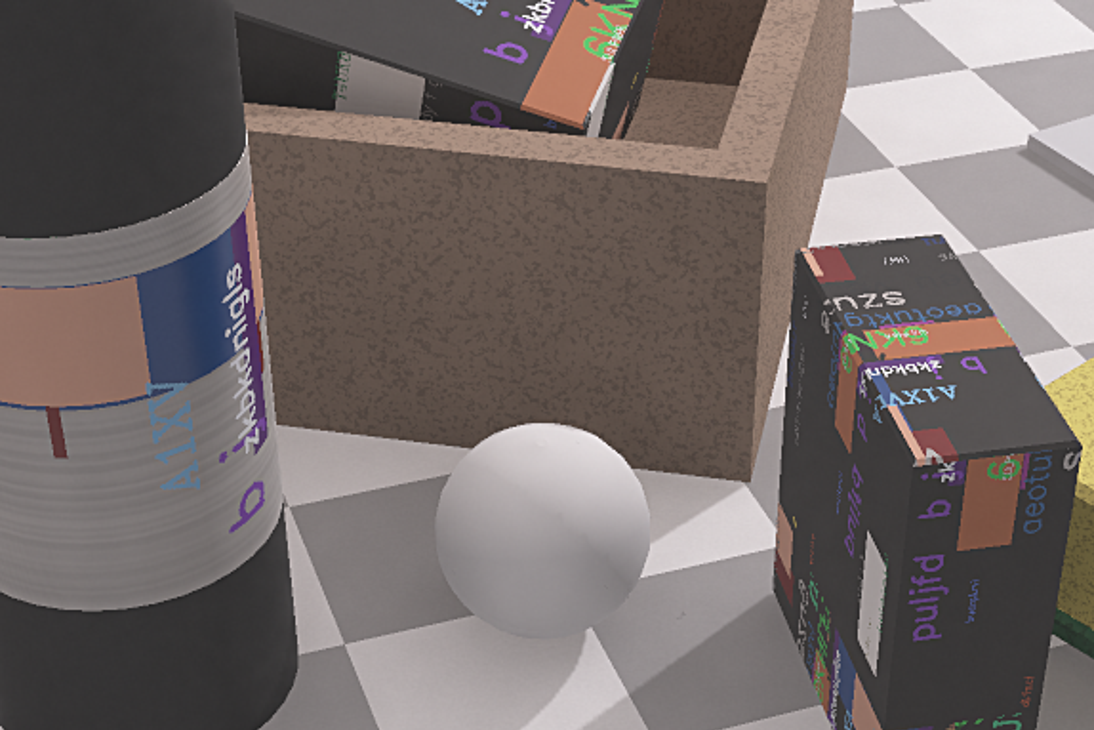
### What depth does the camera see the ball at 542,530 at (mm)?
The camera is 410 mm from the ball at 542,530.

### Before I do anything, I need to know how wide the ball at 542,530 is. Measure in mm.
The ball at 542,530: about 41 mm.

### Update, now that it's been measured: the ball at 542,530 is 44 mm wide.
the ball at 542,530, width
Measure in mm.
44 mm

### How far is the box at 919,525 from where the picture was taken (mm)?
377 mm.

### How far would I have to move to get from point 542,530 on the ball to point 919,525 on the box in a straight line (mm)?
Straight line: 89 mm.

